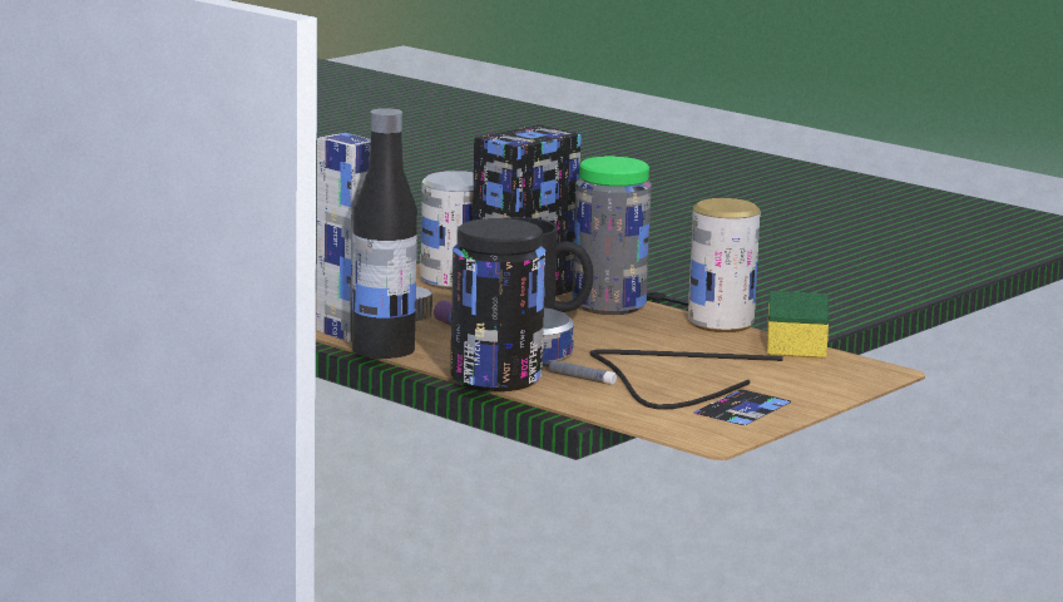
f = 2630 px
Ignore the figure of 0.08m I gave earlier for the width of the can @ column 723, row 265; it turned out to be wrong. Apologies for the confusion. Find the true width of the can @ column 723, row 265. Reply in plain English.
Something like 0.06m.
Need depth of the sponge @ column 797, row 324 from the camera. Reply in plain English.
The depth is 2.51m.
